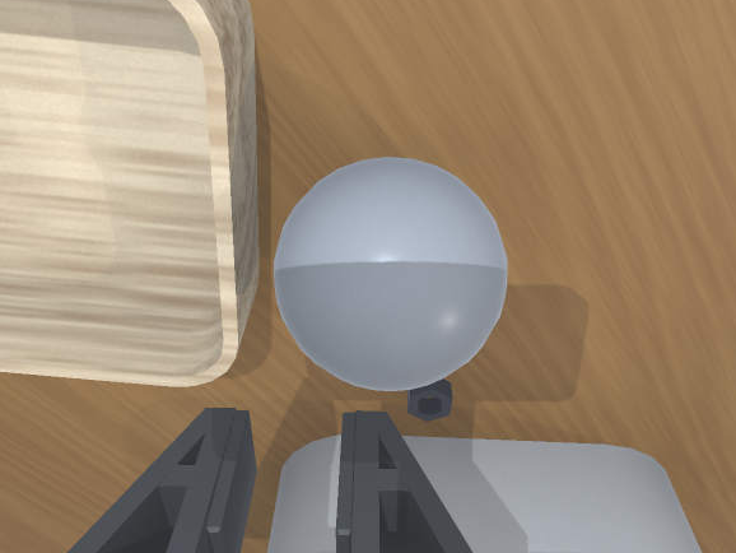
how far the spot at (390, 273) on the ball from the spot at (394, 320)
Approx. 0.8cm.
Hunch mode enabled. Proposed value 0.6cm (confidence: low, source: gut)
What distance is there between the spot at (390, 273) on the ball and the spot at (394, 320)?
Approx. 0.8cm.
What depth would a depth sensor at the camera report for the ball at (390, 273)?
Approx. 10.1cm.
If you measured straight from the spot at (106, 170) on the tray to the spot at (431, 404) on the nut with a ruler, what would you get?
Approx. 11.4cm.
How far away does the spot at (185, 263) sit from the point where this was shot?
Approx. 15.3cm.
